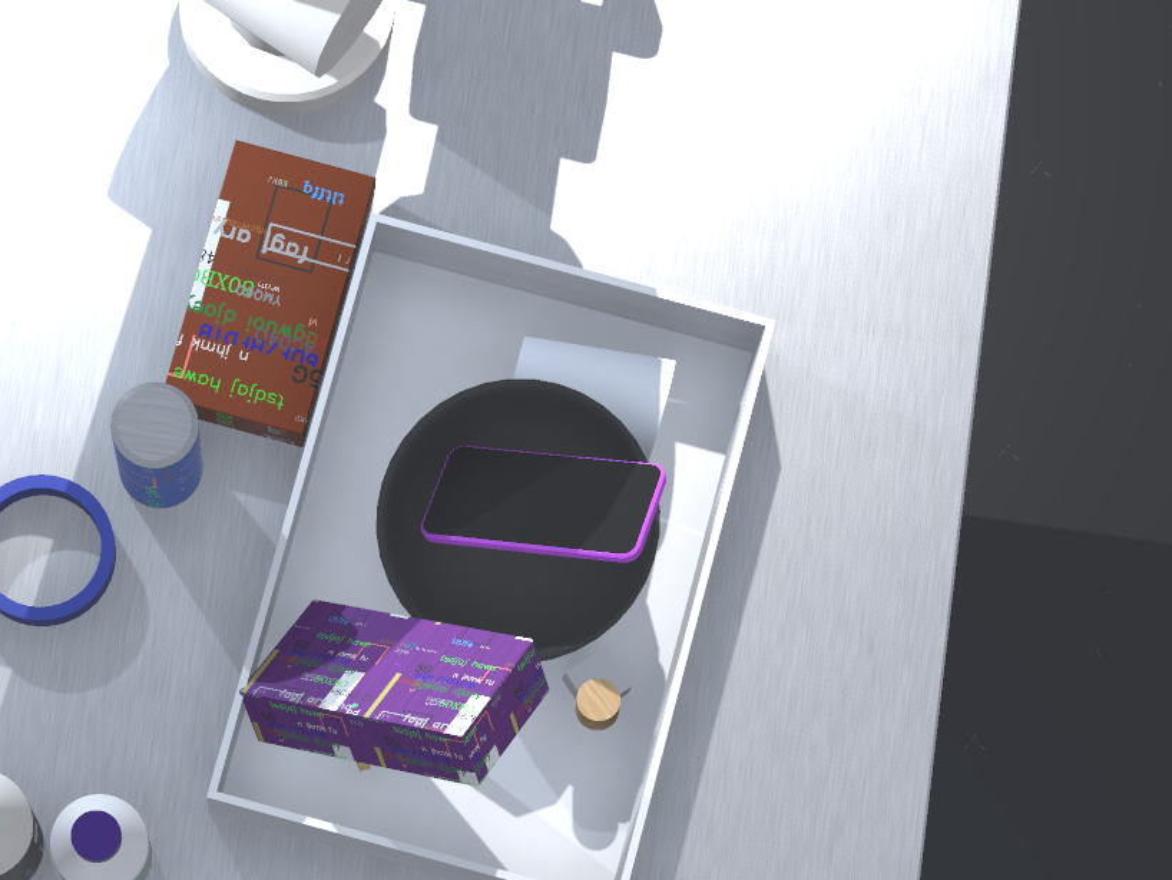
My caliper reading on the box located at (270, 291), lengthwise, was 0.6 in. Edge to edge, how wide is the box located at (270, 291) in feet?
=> Roughly 0.3 feet.
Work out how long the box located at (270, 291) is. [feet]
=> I think there's been a mix-up: it looks like 0.6 feet, not 0.6 in.
